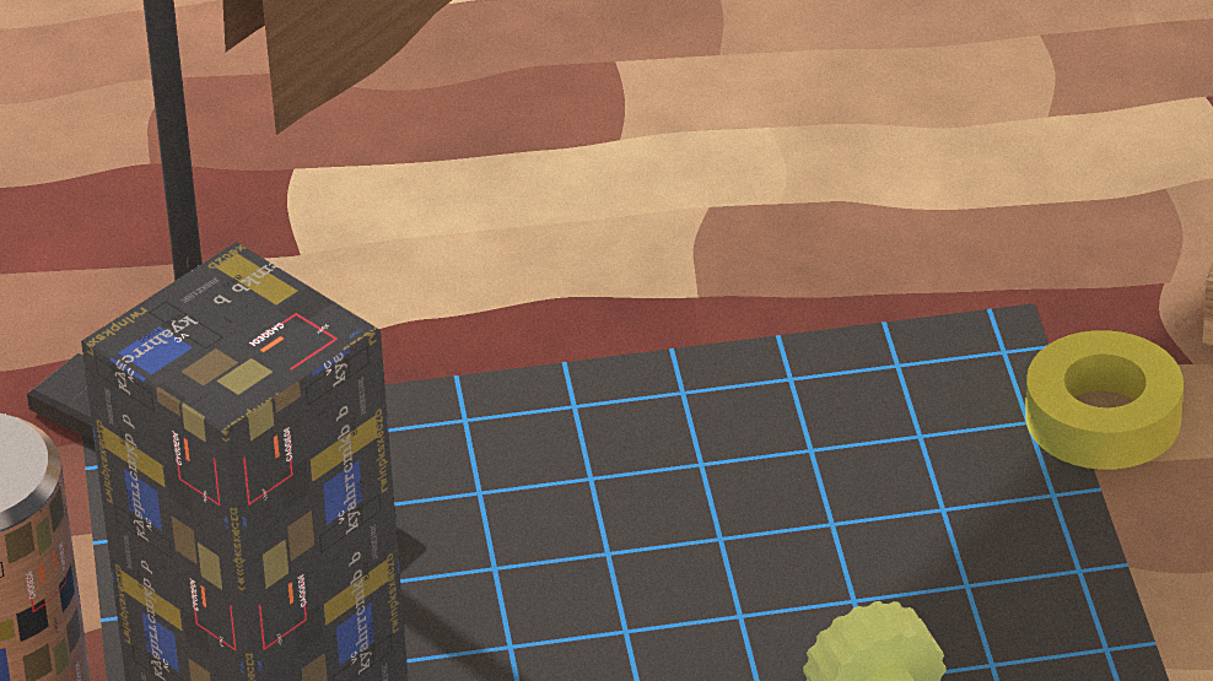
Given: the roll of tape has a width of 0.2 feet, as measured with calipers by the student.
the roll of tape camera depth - 6 feet
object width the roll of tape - 0.2 feet
